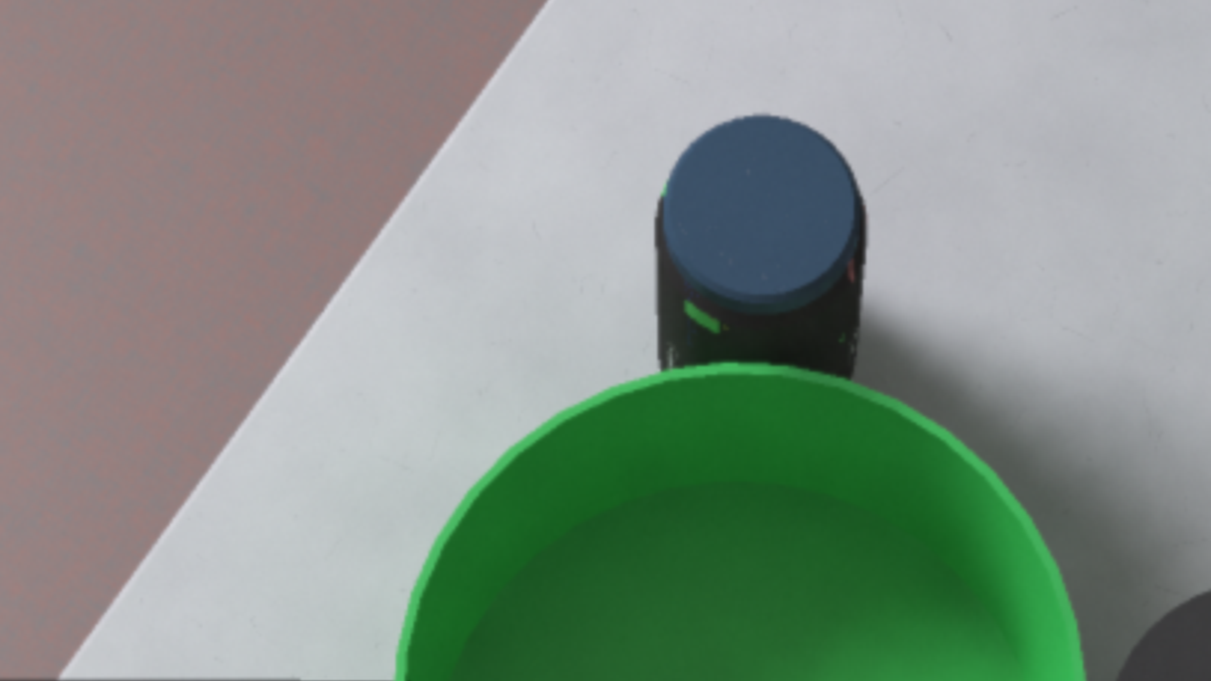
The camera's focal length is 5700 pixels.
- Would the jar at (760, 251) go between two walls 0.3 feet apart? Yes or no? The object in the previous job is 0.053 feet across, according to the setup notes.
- Yes
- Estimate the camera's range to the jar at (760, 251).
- Measured from the camera, the jar at (760, 251) is 5.4 feet away.
